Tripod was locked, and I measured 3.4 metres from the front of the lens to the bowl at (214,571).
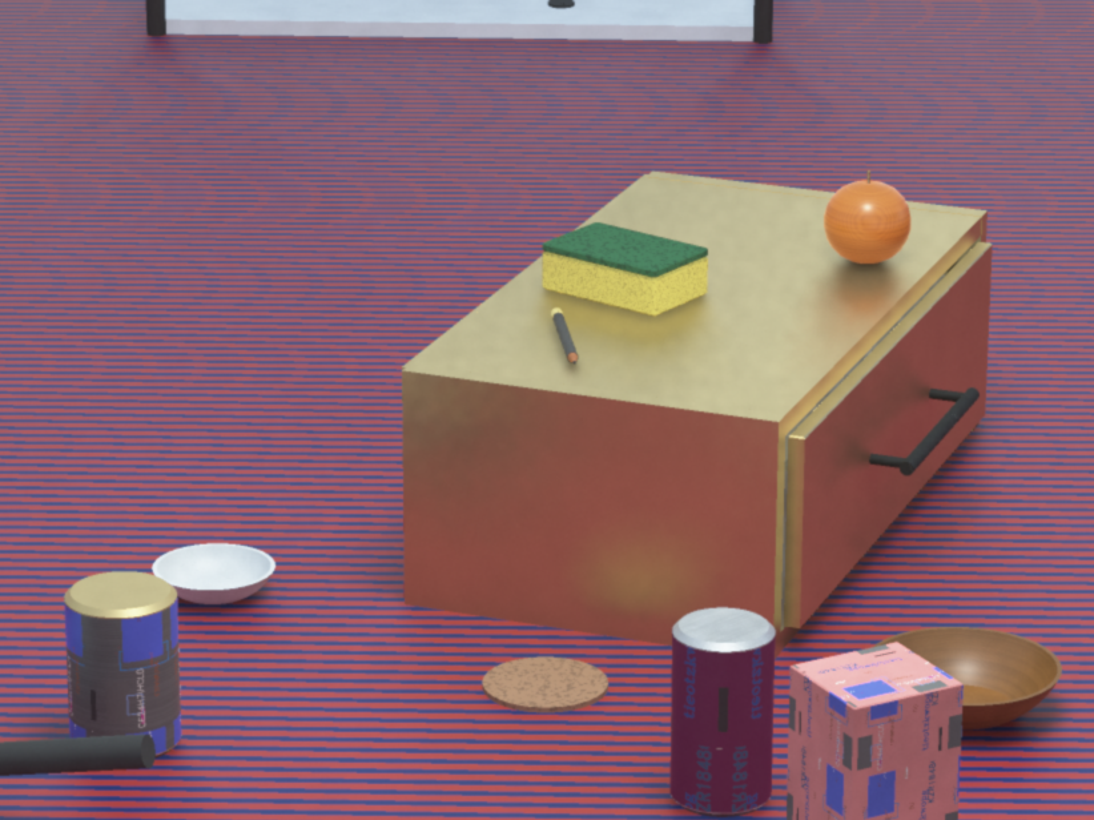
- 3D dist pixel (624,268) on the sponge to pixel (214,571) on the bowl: 0.39 metres.
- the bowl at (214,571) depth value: 3.4 metres.
